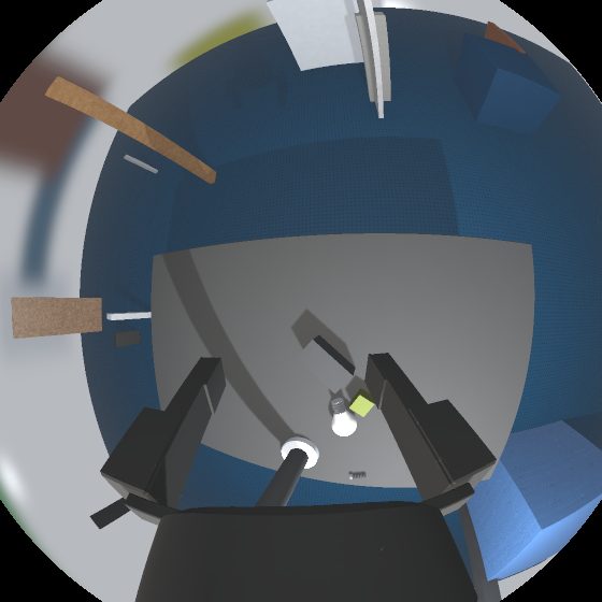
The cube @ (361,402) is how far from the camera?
386 millimeters
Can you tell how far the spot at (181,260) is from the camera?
570 millimeters
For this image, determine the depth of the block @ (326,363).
389 millimeters
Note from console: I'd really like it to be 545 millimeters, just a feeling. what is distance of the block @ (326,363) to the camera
389 millimeters
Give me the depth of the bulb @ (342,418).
390 millimeters
